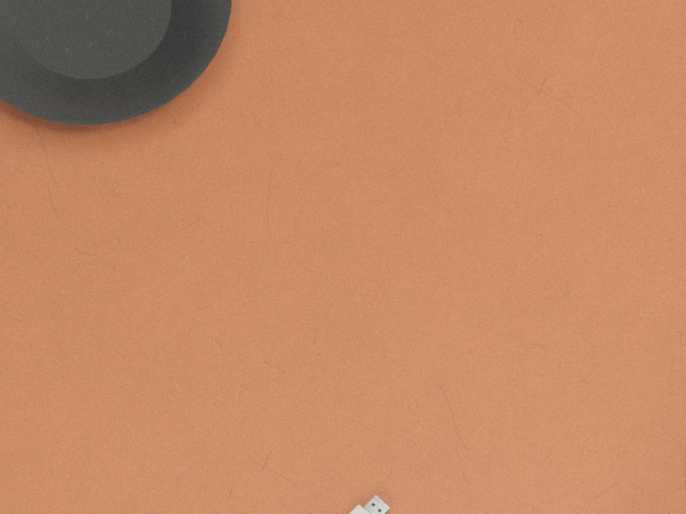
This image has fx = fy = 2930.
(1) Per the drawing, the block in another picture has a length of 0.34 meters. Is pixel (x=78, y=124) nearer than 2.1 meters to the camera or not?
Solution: yes
